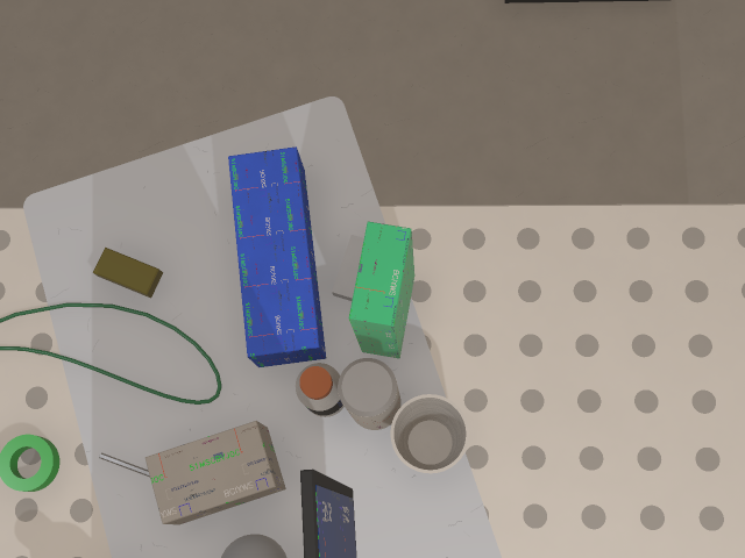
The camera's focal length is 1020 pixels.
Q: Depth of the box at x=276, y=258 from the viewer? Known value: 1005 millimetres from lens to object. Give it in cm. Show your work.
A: Distance = 100.5 cm (from the question)
So the depth is 100.5 cm.
